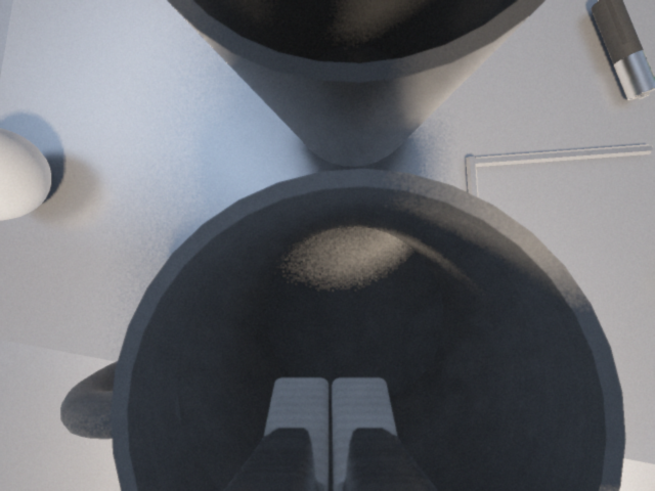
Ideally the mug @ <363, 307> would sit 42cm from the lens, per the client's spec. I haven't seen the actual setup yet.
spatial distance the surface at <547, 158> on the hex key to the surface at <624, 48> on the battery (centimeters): 5.3
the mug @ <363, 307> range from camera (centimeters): 16.9
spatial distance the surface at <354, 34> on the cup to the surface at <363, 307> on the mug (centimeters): 11.9
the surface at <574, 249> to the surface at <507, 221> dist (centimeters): 13.2
